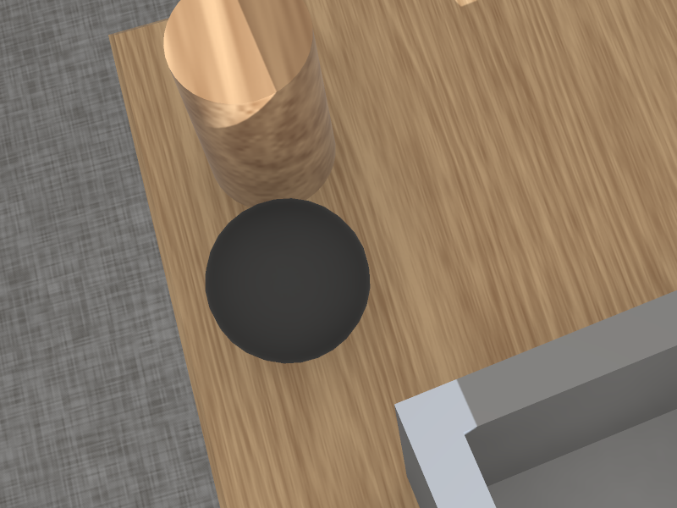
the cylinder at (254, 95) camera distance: 31.3 centimeters
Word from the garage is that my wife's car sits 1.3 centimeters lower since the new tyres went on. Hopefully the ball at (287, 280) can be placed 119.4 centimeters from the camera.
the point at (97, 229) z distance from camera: 125.7 centimeters
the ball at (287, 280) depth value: 32.1 centimeters
